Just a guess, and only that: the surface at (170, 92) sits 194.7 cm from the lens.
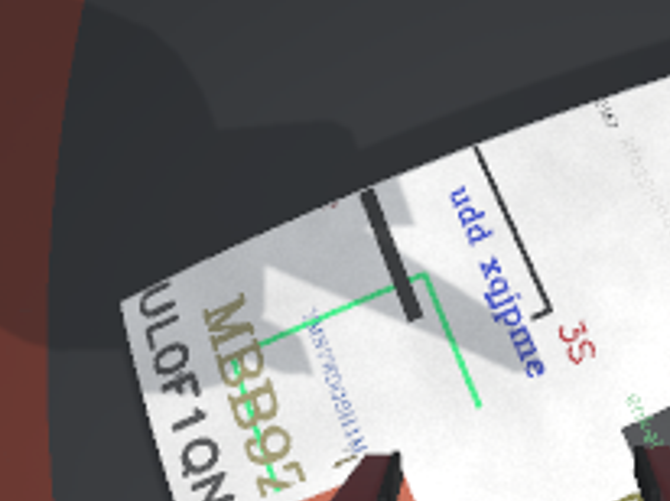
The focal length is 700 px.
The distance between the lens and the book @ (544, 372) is 13.9 cm.
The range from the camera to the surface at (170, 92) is 20.5 cm.
